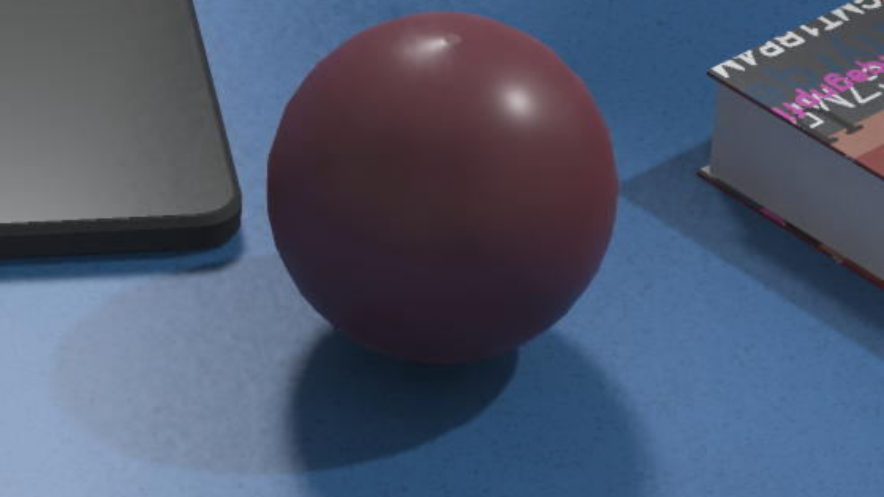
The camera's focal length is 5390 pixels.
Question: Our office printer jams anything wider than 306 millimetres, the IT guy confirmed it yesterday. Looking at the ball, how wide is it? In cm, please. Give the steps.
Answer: Distance from the camera ≈ 101.1 cm
Opposite edges: (266, 187), (617, 187)
Apparent size = 617 − 266 = 351 px
True size = distance from the camera × apparent size / focal length = 101.1 × 351 / 5390 = 6.6 cm
